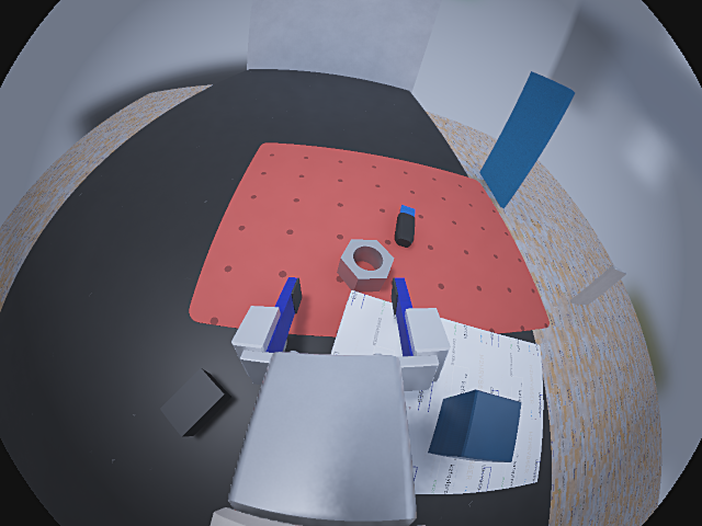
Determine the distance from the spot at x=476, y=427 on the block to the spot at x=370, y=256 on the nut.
Around 6in.
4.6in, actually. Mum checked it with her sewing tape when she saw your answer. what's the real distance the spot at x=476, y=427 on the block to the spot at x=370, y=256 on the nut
Straight line: 4.6in.
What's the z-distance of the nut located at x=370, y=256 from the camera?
6.2in from the camera.
